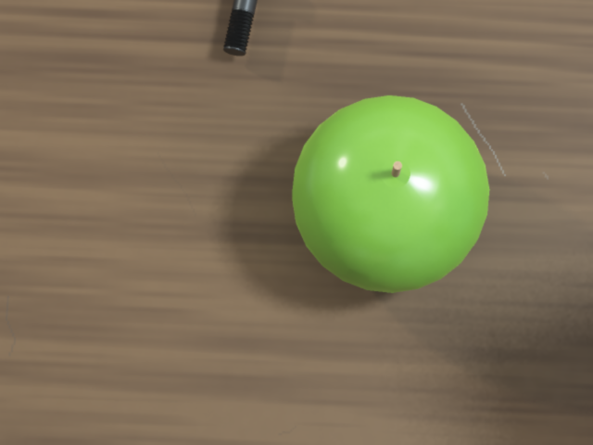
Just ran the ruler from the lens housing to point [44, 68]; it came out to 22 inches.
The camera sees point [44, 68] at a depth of 22 inches.
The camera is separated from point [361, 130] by 20 inches.
